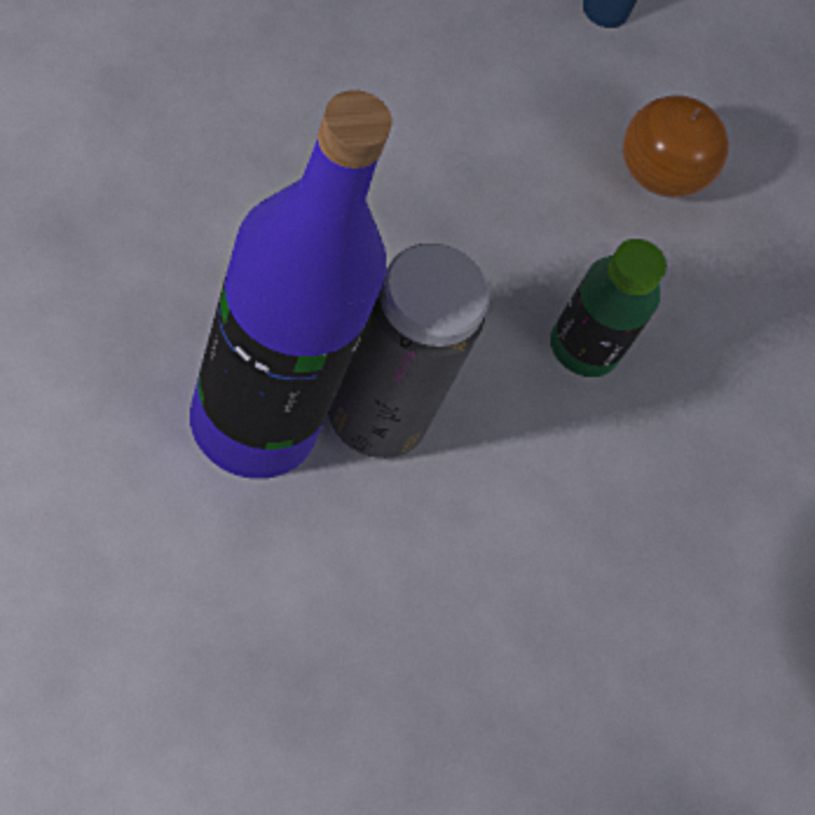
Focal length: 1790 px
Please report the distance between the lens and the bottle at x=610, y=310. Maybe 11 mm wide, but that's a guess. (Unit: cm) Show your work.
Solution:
True size ≈ 4.4 cm
Endpoints: (578, 284), (642, 327)
Size in the image = sqrt((642 - 578)^2 + (327 - 284)^2) = 77 px
Depth = focal length * true size / size in the image = 1790 * 4.4 / 77 = 102.3 cm
